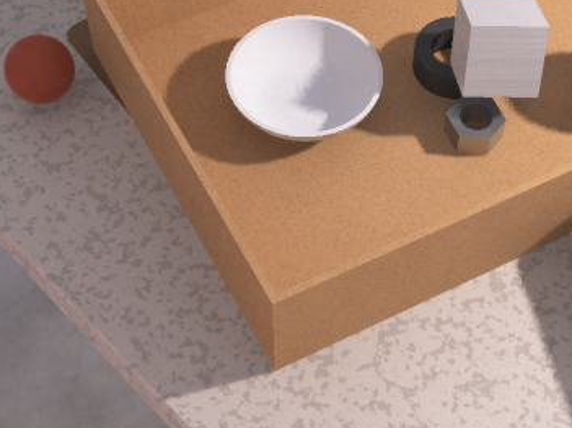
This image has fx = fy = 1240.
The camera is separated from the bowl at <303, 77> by 785 millimeters.
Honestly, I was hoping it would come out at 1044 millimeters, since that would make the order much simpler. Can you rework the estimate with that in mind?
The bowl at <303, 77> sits 785 millimeters from the camera.
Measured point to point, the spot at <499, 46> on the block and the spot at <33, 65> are 278 millimeters apart.
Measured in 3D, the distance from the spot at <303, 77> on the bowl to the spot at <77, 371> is 887 millimeters.
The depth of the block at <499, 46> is 714 millimeters.
